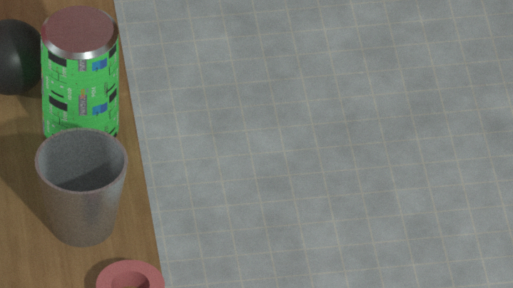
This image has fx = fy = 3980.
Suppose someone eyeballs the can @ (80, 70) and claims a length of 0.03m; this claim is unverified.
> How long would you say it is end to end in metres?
0.1
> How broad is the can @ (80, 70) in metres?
0.06
